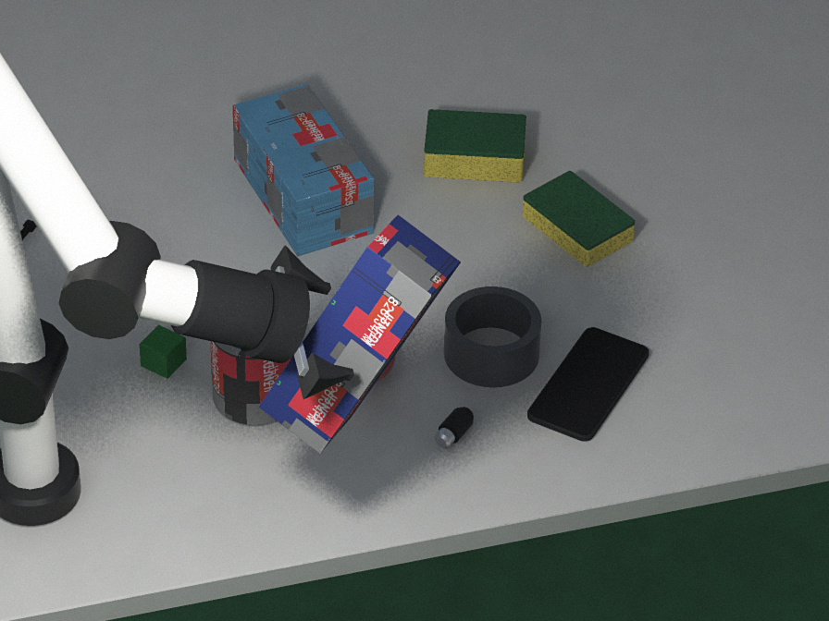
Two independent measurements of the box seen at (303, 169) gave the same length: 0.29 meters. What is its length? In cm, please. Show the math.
Real span = 29.0 cm (from the question)
Answer: 29.0 cm
